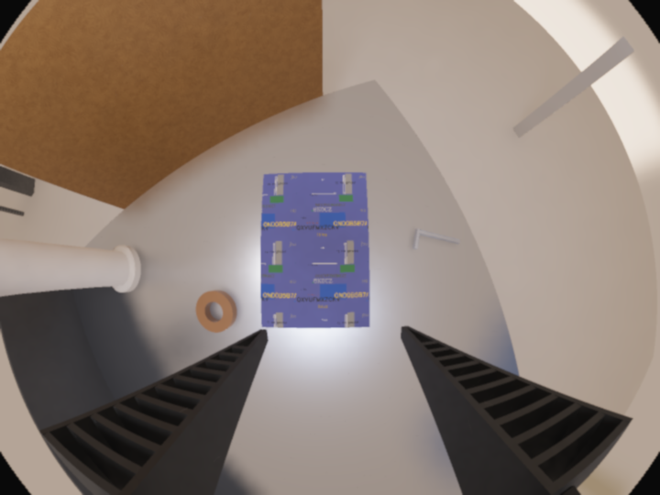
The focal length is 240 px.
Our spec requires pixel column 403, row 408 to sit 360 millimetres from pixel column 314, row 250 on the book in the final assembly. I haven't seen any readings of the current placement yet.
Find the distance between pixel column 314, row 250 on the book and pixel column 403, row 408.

approximately 310 millimetres

